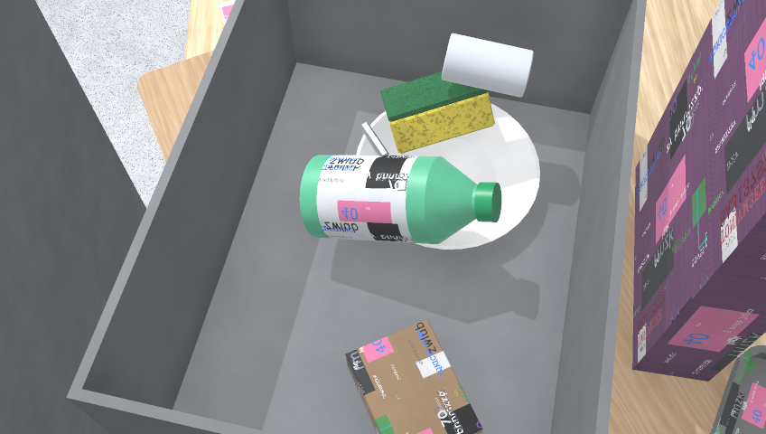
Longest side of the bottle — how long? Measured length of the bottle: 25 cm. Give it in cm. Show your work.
Physical size ≈ 25.0 cm (given)
No estimate is needed, so the answer is 25.0 cm.
